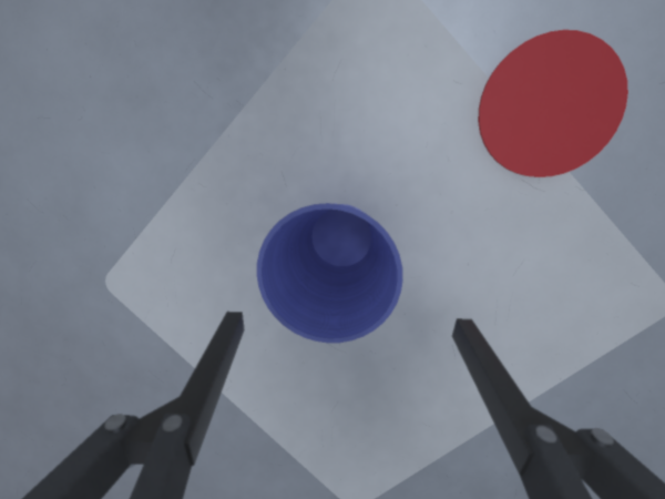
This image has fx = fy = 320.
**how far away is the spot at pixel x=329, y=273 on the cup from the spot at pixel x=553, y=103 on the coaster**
20.8 cm

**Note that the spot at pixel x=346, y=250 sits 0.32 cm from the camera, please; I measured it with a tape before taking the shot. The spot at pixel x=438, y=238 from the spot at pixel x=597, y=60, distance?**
Around 16.2 cm.

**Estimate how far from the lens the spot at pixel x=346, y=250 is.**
That 0.32 cm doesn't fit this picture. I'd estimate 27.3 cm.

